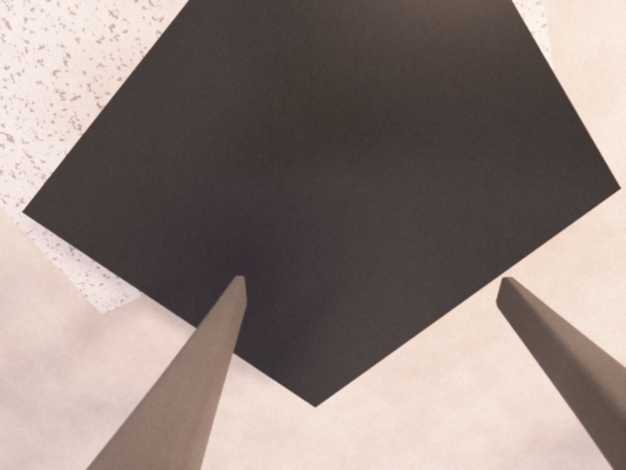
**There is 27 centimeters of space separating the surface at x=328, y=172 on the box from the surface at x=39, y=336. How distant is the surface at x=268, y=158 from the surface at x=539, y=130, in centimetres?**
12.6 centimetres

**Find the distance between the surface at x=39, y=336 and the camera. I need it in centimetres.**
29.3 centimetres

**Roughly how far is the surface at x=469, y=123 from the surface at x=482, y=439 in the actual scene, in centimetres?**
35.5 centimetres

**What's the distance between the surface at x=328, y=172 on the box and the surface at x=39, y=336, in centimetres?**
27 centimetres

